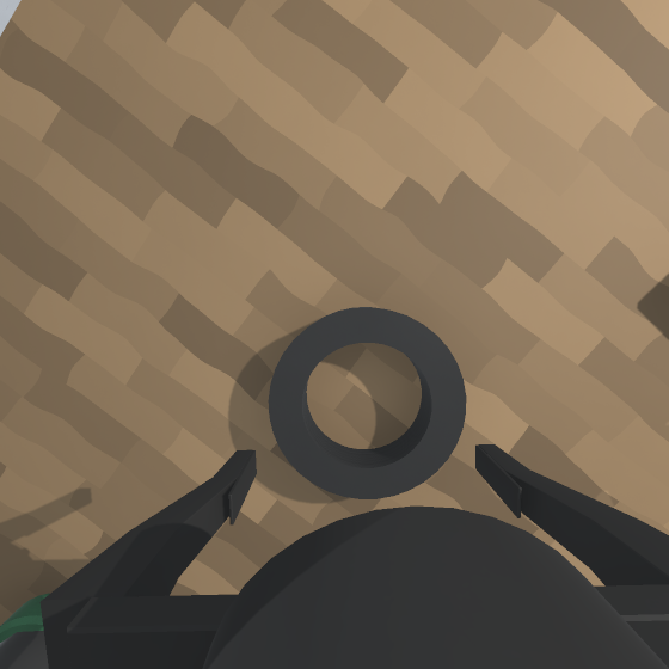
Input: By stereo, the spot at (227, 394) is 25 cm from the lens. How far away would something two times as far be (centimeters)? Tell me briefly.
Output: That would be 50 cm.
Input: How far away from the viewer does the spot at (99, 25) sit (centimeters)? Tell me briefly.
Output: The camera is 22.3 cm from the spot at (99, 25).
